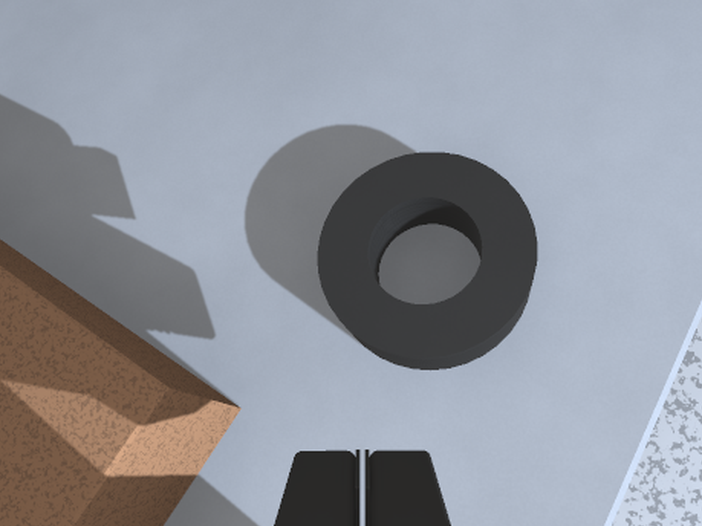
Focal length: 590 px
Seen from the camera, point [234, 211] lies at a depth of 0.203 metres.
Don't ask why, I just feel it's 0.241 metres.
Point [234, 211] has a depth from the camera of 0.203 metres.
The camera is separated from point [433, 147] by 0.196 metres.
